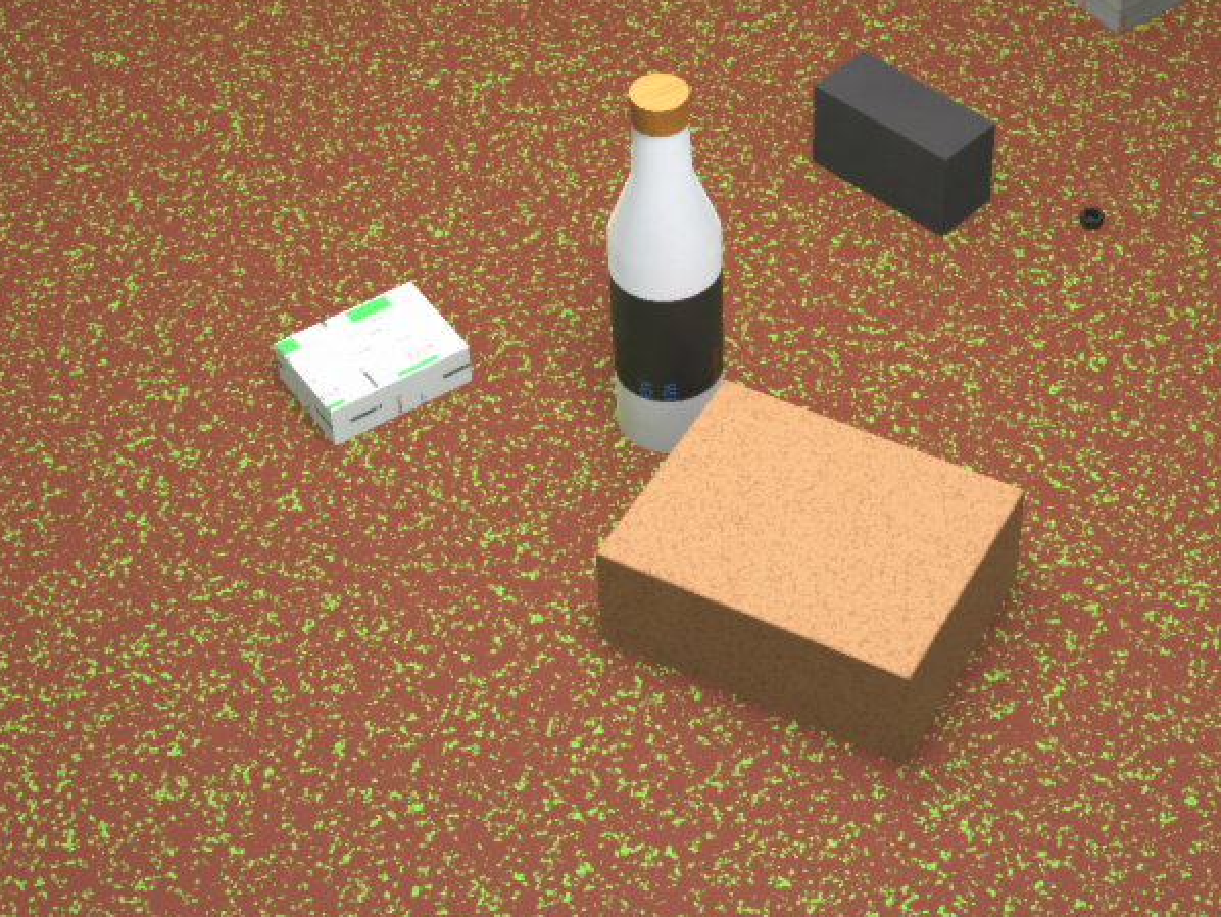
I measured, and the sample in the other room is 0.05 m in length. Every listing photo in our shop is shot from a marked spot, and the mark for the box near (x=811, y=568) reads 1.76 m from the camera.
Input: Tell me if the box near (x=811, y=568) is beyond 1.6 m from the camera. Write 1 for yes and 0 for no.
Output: 1
